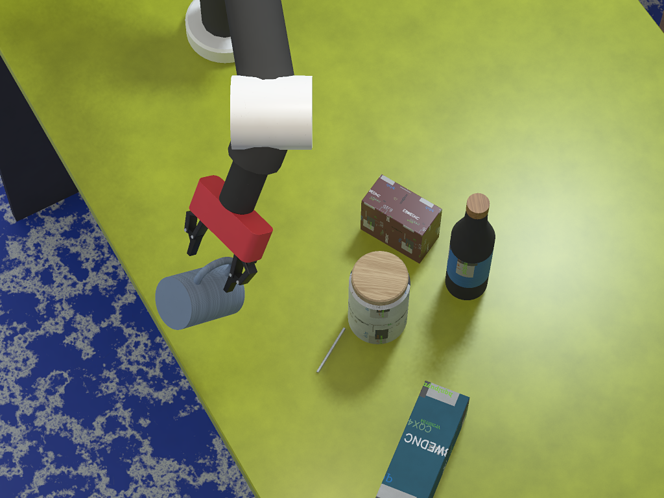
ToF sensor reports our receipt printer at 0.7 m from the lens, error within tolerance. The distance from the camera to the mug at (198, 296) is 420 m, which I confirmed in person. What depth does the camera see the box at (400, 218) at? 2.6 m
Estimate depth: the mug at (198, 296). Roughly 2.4 m. The 420 m figure must have the wrong number or unit.
